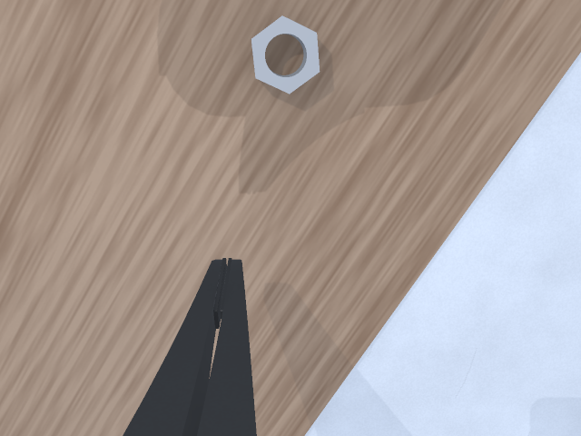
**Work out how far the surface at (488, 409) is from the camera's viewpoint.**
Around 221mm.

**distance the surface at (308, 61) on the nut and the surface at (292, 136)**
approx 26mm

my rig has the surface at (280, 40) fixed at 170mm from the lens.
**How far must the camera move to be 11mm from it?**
Going by the figure you gave, it's 159mm.

